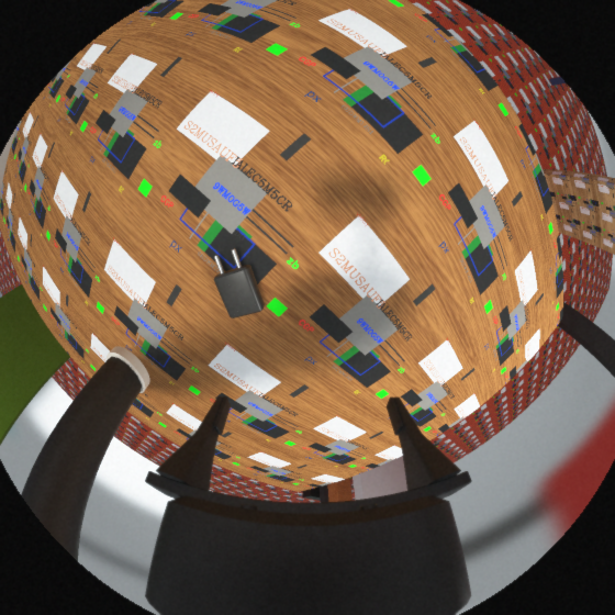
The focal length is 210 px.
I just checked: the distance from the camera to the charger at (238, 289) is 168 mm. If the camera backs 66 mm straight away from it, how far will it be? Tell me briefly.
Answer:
Going by the figure you gave, it's 234 mm.
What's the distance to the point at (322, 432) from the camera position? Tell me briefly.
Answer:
The depth is 283 mm.
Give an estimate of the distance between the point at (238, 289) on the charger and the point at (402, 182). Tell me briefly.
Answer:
I get 162 mm.
